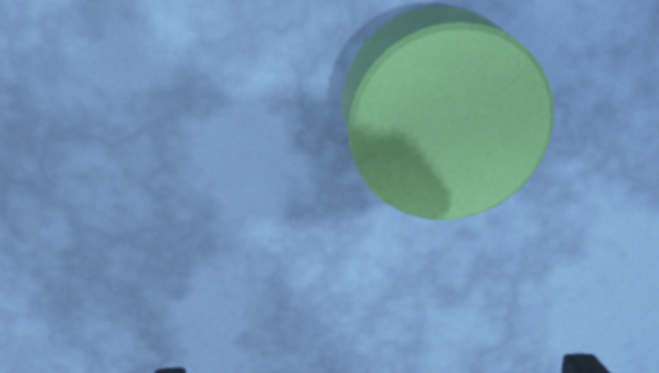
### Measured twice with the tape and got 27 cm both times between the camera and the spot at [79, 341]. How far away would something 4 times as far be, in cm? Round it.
108 cm

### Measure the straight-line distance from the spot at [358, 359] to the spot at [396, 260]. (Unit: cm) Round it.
5 cm

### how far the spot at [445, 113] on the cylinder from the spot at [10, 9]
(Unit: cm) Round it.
14 cm

